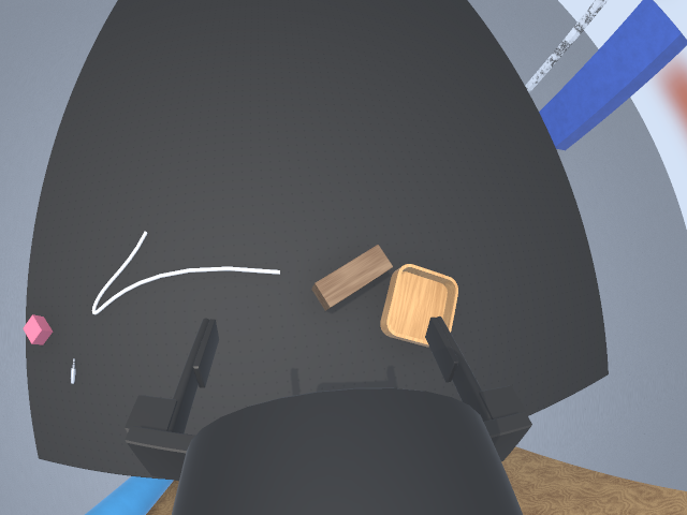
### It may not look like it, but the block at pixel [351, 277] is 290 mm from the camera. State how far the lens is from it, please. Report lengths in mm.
290

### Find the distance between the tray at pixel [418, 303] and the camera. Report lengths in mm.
327

